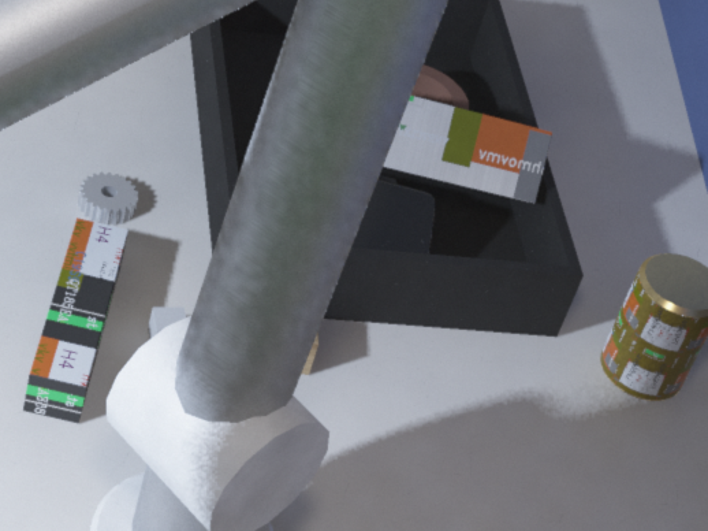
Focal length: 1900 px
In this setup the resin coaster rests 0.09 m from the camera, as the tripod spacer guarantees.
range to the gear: 1.64 m.
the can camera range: 1.56 m.
